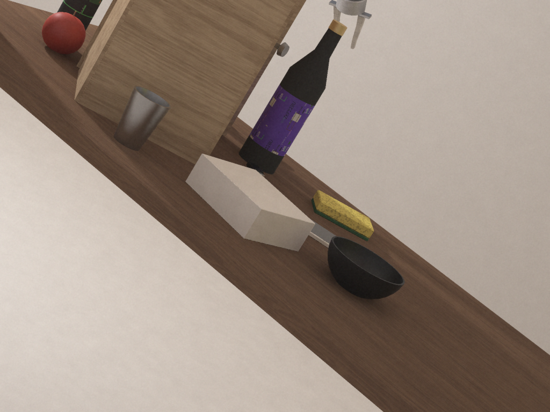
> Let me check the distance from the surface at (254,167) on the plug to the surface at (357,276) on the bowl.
0.46 m
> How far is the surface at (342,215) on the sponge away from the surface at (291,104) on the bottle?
0.22 m
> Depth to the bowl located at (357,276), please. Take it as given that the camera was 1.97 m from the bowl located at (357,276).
1.97 m
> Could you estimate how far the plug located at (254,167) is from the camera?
2.36 m
